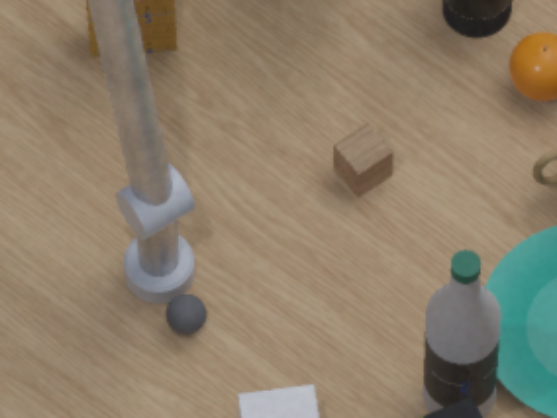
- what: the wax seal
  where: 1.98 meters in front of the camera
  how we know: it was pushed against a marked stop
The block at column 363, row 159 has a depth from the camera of 5.55 meters.
